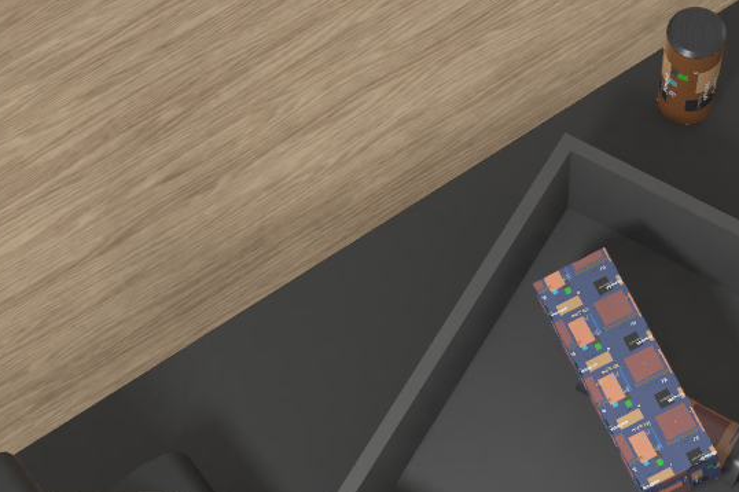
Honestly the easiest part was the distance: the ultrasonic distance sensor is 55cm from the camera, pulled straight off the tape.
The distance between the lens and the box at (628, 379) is 161cm.
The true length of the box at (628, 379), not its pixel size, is 22cm.
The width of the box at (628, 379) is 7cm.
